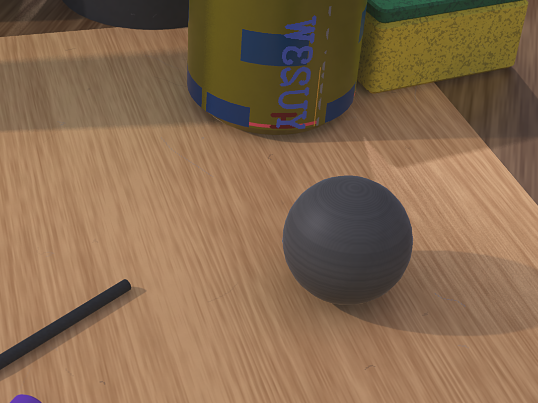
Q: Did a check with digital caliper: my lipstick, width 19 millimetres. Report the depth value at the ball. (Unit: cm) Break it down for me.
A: Actual span ≈ 3.9 cm
Edges: (282, 240), (412, 240)
Span in pixels = 412 - 282 = 130 px
Focal length ≈ 1050 px
Depth = focal length × actual span / span in pixels = 1050 × 3.9 / 130 = 31.5 cm
